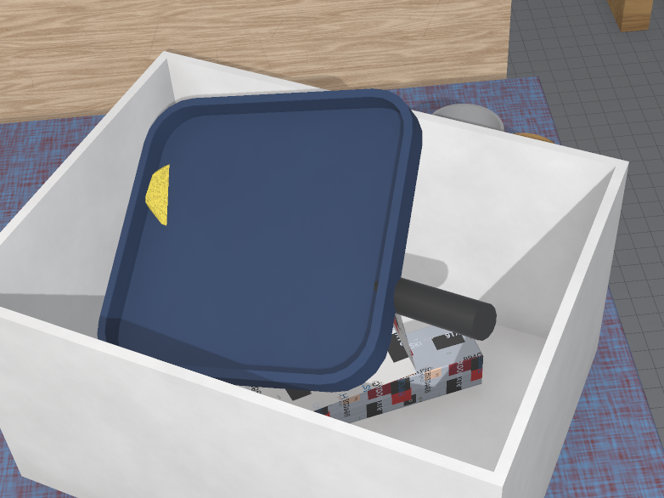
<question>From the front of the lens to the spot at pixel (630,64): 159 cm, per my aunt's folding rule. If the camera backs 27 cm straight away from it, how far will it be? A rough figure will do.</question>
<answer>186 cm</answer>
